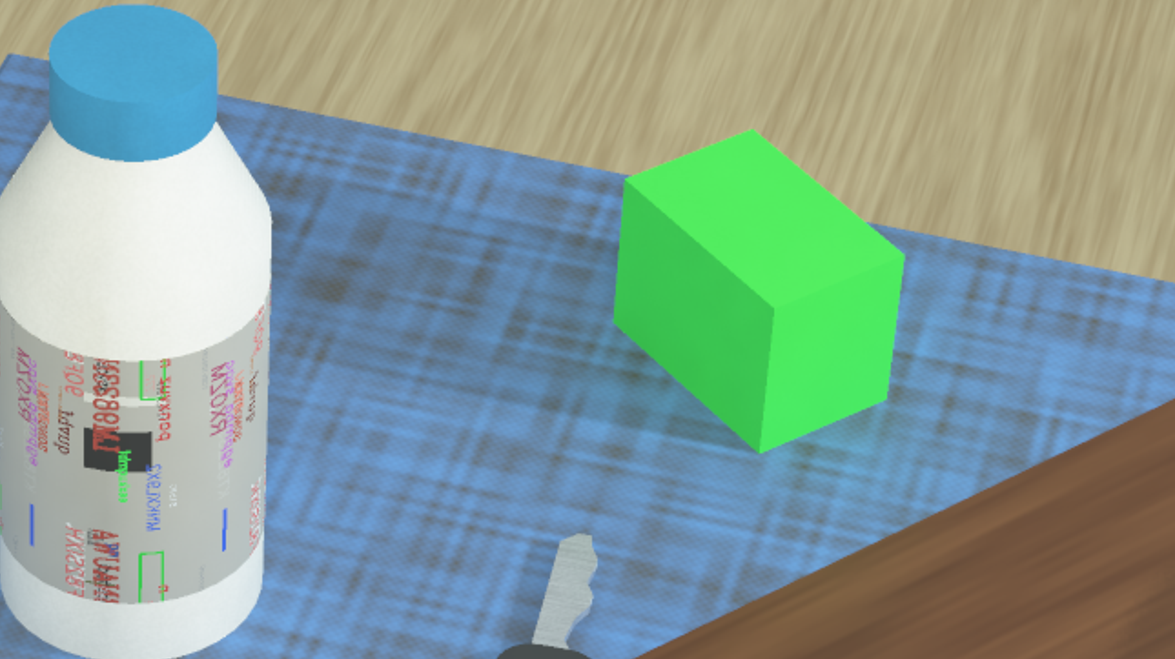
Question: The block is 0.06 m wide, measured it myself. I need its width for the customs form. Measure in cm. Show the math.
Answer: Physical size ≈ 6.0 cm (given)
No estimate is needed, so the answer is 6.0 cm.
